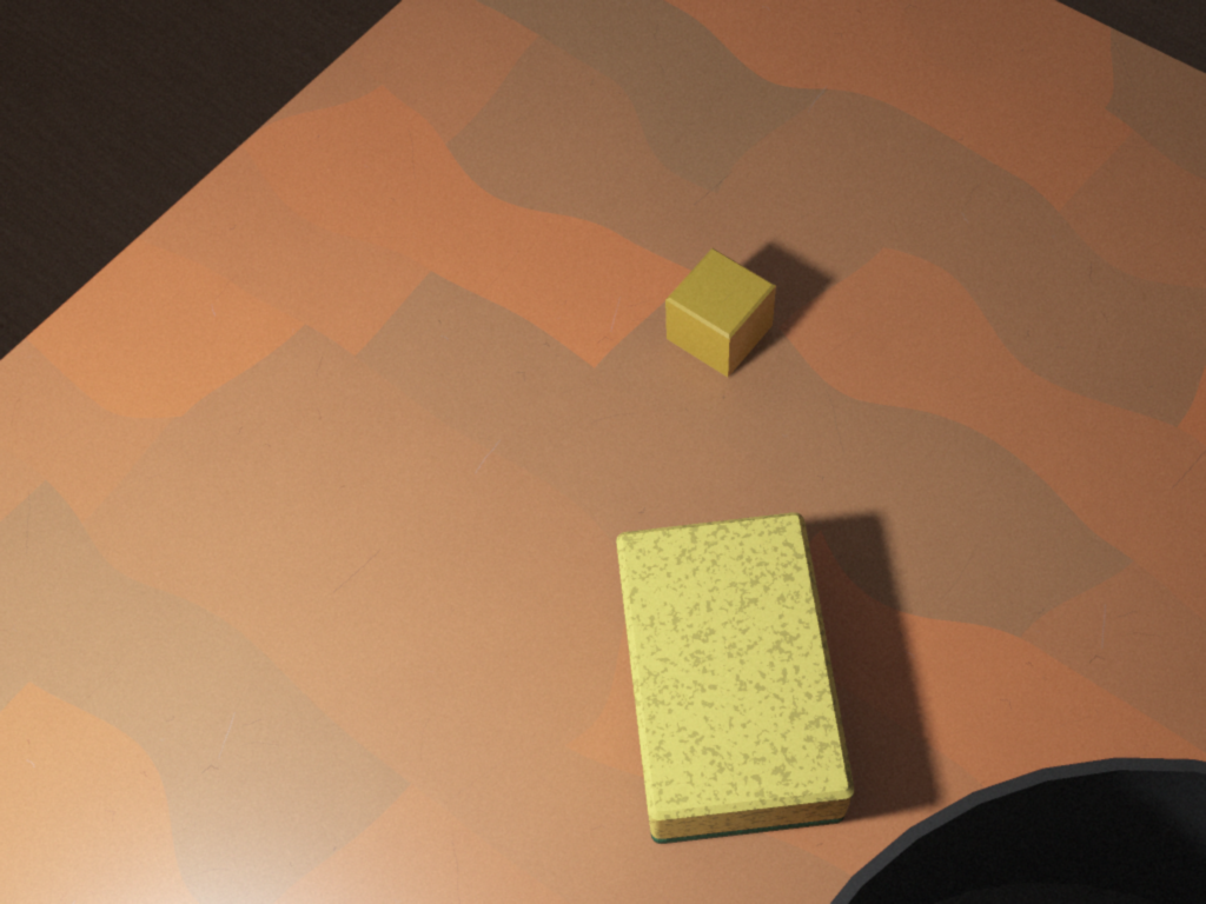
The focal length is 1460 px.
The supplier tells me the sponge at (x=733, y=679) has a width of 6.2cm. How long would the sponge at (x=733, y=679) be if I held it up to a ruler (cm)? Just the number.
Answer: 10
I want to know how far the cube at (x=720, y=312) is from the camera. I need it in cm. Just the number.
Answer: 52.8
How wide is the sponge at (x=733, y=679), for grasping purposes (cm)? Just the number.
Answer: 6.2
